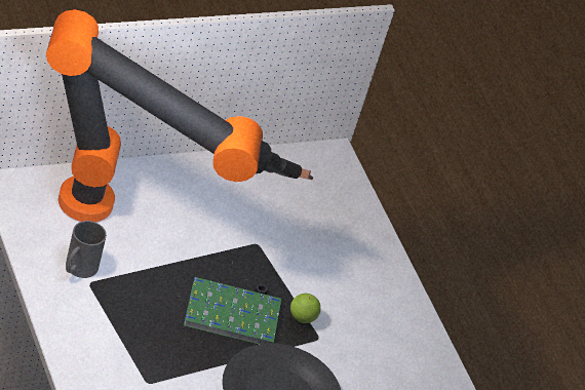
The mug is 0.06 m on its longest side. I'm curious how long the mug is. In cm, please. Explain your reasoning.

Real size = 6.0 cm (given)
So the length is 6.0 cm.
